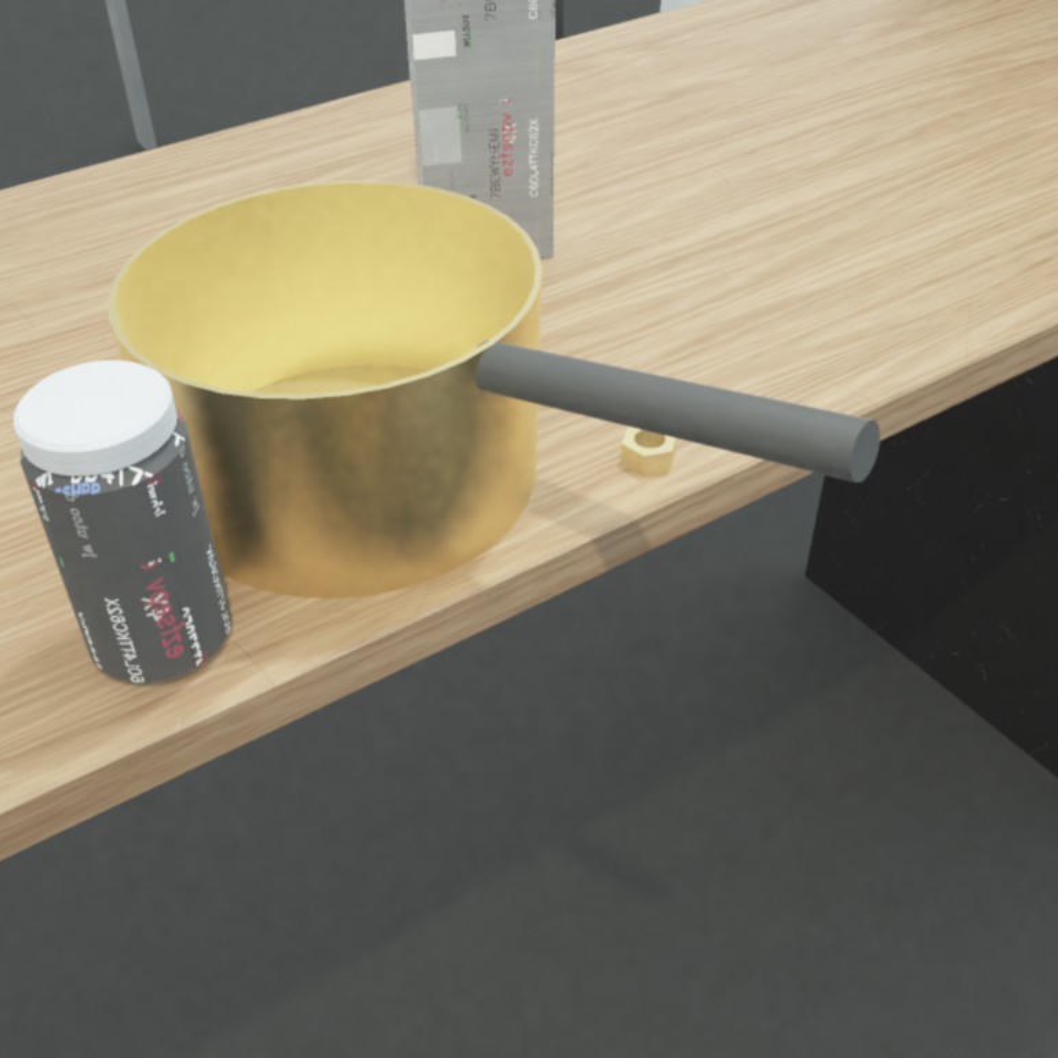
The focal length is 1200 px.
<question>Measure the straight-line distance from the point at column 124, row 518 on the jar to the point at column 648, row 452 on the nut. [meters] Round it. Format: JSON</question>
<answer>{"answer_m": 0.27}</answer>
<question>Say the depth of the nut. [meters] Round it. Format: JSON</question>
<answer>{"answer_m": 0.61}</answer>
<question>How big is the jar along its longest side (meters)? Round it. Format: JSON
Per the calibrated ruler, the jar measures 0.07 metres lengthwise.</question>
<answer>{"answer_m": 0.07}</answer>
